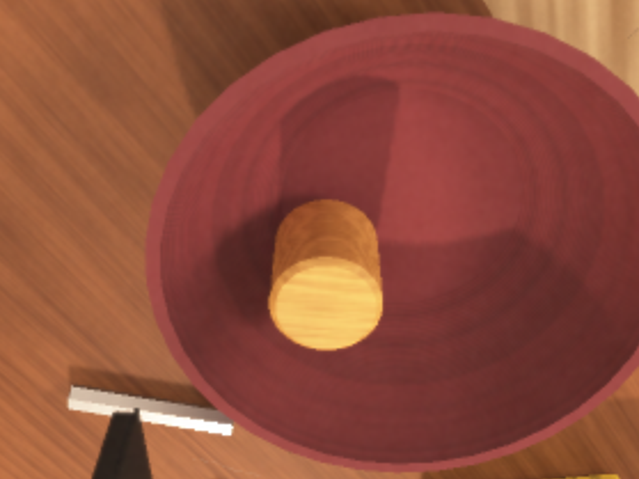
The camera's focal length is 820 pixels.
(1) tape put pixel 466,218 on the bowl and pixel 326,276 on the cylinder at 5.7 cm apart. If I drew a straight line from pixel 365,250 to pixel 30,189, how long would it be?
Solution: 10.5 cm
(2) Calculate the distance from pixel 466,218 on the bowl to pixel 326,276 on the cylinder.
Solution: 5.7 cm
